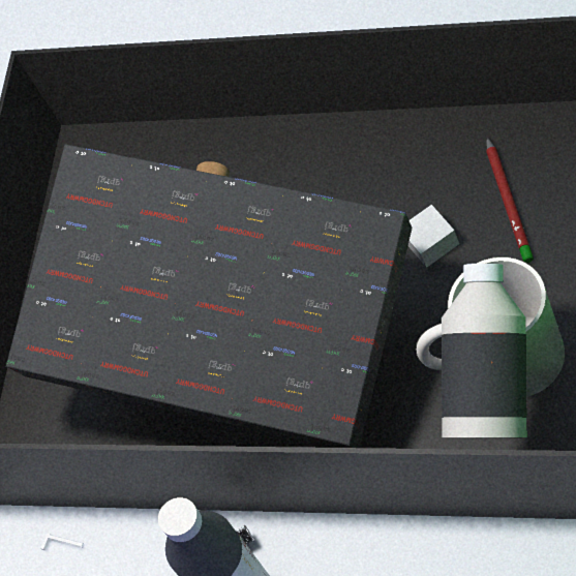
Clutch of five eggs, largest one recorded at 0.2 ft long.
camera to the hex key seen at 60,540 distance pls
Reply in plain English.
It's 5.5 ft away.
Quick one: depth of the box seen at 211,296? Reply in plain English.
5.3 ft from the camera.
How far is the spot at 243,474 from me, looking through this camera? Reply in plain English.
The camera is 5.2 ft from the spot at 243,474.
